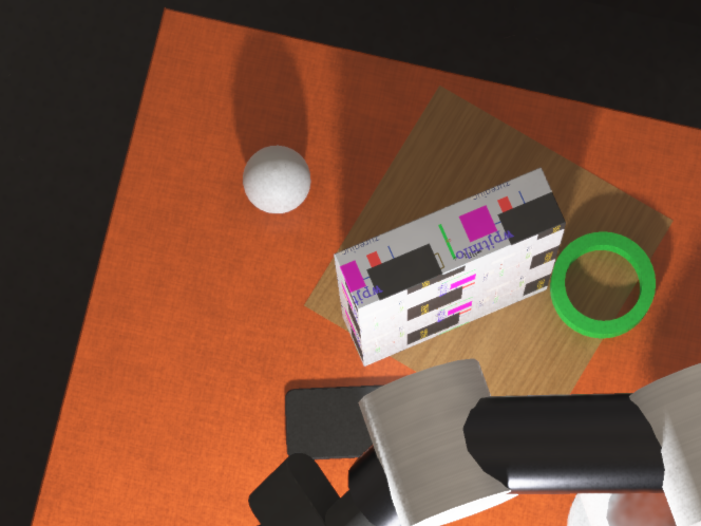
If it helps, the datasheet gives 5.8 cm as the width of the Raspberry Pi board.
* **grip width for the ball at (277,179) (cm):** 6
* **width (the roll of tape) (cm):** 10
